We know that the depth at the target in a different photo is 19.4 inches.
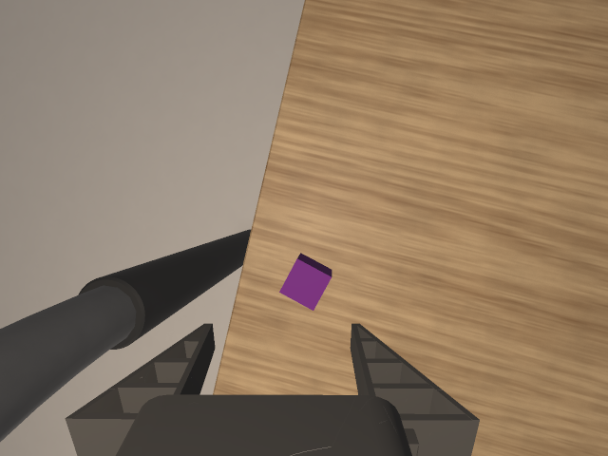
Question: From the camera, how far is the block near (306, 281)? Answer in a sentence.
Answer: The block near (306, 281) is at a depth of 14 inches.

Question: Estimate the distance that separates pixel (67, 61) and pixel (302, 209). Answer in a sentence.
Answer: From pixel (67, 61) to pixel (302, 209) it is 47.8 inches.

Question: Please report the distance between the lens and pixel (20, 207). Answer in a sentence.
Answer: Pixel (20, 207) has a depth from the camera of 46.7 inches.

